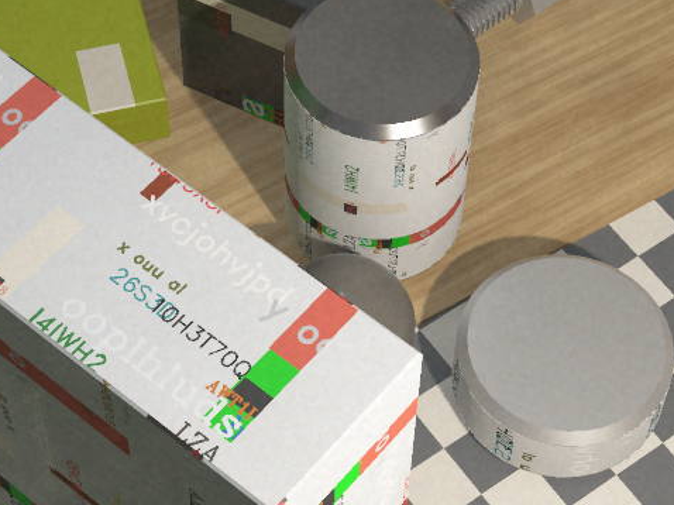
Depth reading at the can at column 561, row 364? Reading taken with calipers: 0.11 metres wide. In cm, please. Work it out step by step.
True span ≈ 11.0 cm (given)
Opposite edges: (457, 331), (665, 400)
Span in the image = √((665 − 457)² + (400 − 331)²) = 219 px
Focal length ≈ 2030 px
Depth = focal length × true span ÷ span in the image = 2030 × 11.0 ÷ 219 = 102.0 cm
